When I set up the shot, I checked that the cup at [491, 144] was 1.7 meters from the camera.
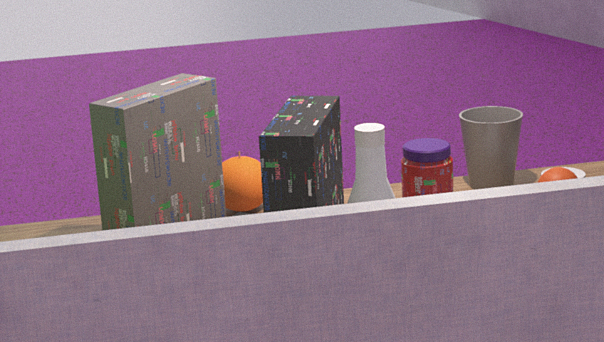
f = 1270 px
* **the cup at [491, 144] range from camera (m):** 1.7
